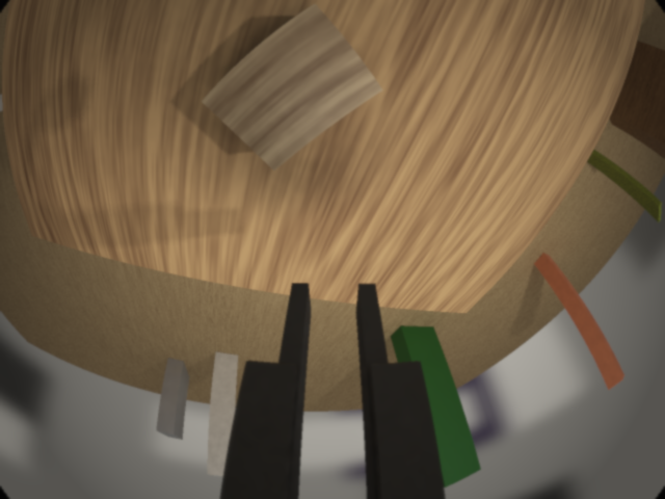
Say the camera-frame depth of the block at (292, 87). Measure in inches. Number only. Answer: 4
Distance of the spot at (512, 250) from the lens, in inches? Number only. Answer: 10.1
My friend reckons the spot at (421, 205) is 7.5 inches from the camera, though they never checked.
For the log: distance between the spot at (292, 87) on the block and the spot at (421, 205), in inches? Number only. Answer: 5.5
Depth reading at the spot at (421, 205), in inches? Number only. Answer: 7.9
